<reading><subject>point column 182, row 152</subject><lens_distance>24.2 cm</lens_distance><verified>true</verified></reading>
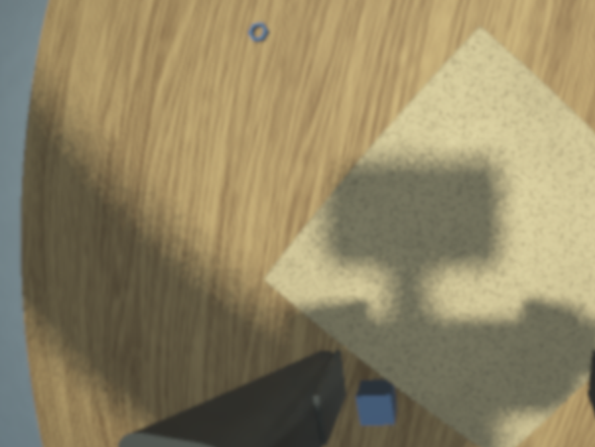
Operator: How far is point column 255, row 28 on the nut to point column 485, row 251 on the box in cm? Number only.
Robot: 14.2
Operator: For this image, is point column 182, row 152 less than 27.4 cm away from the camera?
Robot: yes
